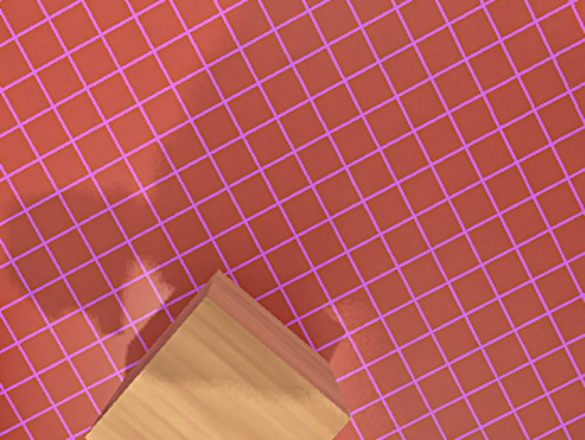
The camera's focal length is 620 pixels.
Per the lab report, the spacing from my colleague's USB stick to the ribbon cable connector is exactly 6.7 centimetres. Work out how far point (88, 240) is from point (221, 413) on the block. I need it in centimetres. Roughly 8.9 cm.
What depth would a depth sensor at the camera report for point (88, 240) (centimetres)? Roughly 22.6 cm.
